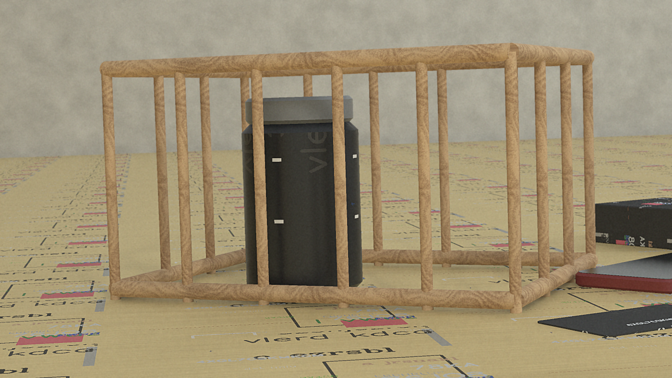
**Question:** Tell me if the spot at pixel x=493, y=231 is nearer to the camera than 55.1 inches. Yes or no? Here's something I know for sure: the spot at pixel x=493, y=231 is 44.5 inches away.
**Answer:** yes

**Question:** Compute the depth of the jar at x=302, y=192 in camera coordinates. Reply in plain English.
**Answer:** Depth: 30.3 inches.

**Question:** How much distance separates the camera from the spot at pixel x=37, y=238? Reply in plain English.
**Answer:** It's 47.1 inches away.

